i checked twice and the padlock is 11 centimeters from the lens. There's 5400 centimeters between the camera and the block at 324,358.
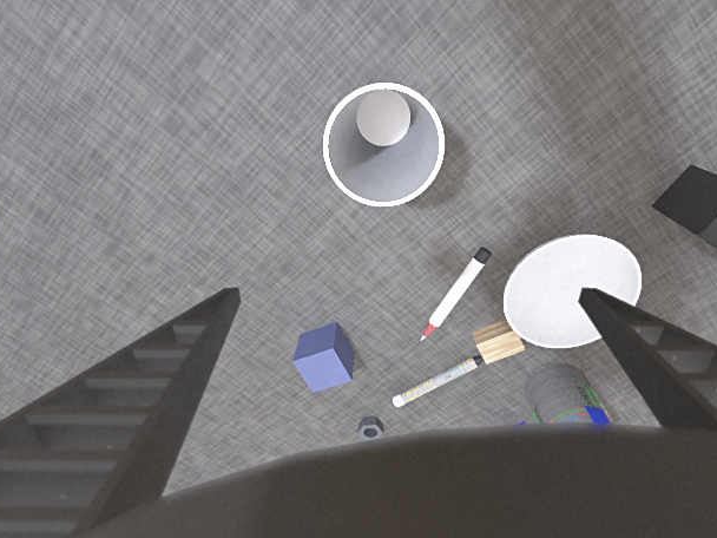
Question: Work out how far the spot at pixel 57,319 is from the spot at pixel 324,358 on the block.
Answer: ~29.9 centimeters

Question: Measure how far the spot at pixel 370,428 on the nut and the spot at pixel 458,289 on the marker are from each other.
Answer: ~22.1 centimeters

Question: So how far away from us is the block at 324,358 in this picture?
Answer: About 41.1 centimeters, going by the photo. Is 5400 centimeters a typo?

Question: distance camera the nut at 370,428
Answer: ~51.5 centimeters

